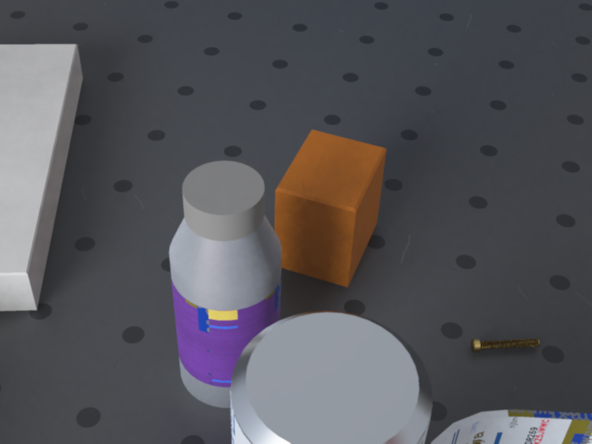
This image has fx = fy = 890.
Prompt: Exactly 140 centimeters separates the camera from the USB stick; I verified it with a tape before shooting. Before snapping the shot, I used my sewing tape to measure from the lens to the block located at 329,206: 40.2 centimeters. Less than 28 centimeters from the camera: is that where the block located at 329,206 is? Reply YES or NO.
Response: NO

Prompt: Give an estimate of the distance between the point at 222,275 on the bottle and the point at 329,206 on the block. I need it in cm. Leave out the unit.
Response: 8.9

